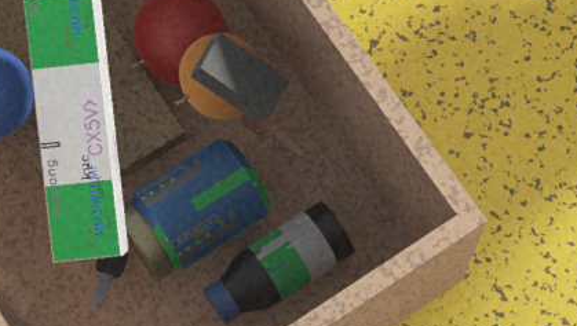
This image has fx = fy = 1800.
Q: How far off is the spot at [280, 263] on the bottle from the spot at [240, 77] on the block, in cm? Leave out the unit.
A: 13.6
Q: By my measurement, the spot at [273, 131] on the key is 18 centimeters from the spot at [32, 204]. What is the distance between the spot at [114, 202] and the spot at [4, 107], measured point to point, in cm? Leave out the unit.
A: 11
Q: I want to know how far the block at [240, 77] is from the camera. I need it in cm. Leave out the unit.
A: 118.5
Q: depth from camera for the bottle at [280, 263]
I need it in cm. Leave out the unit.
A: 122.8
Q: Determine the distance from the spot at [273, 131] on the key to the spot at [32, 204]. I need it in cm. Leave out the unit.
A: 18
